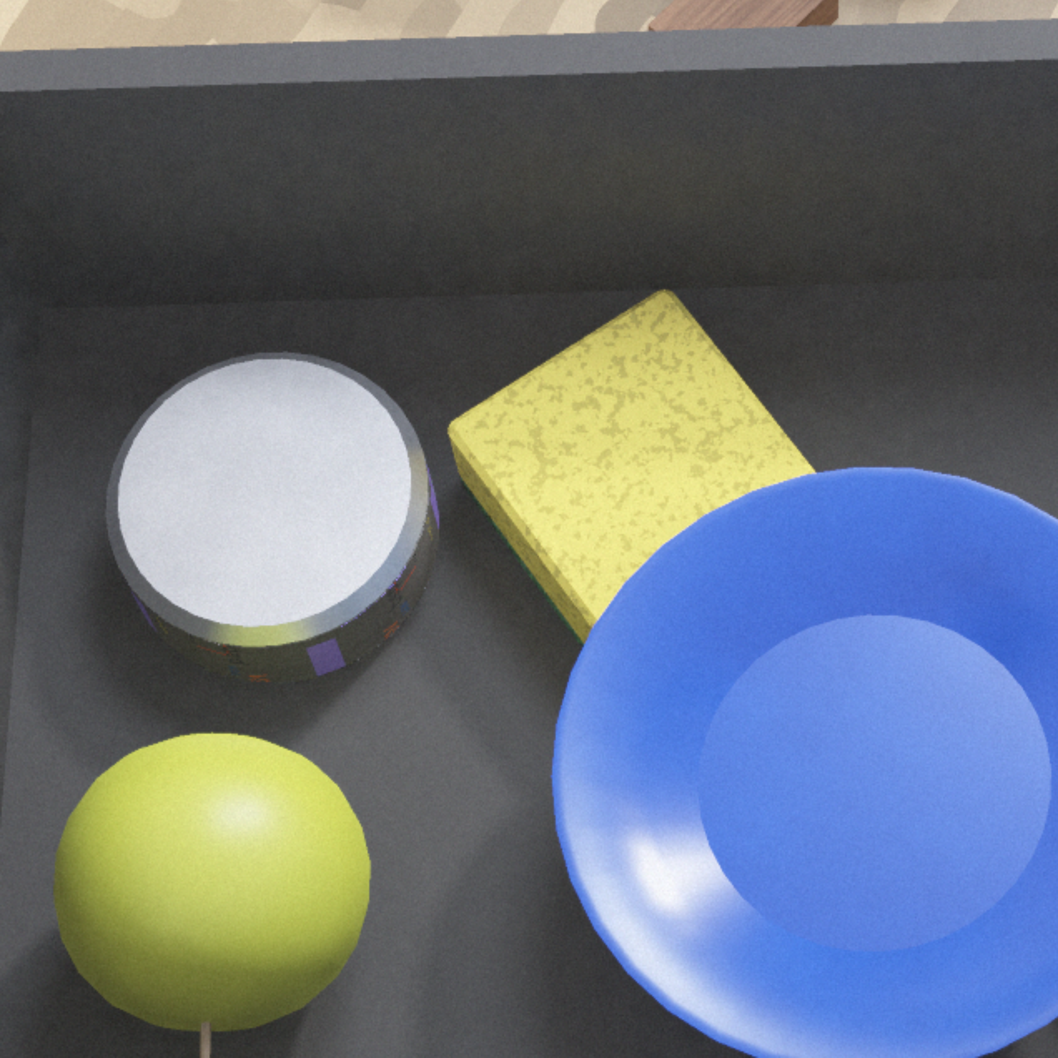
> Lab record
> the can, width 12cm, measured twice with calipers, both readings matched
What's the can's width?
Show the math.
Actual size ≈ 12.0 cm (from the question)
Answer: 12.0 cm
